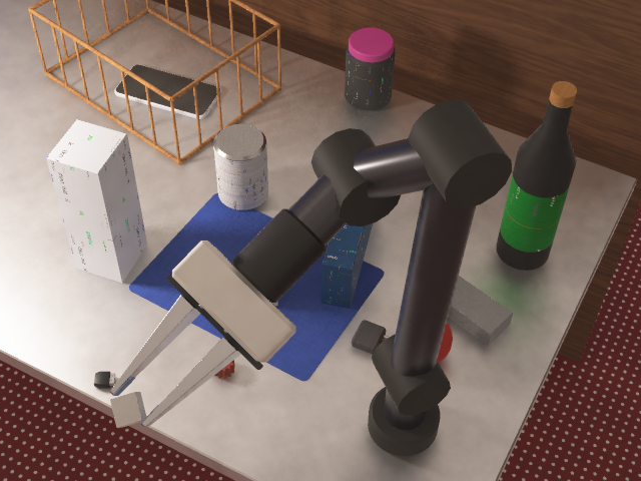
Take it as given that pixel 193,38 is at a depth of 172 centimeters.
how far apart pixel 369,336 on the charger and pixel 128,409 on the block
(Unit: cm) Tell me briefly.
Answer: It comes to 43 centimeters.
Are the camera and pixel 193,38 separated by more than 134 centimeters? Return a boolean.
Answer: True
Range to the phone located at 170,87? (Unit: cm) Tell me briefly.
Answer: The camera is 163 centimeters from the phone located at 170,87.
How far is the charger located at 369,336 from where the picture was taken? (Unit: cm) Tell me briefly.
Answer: It's 131 centimeters away.
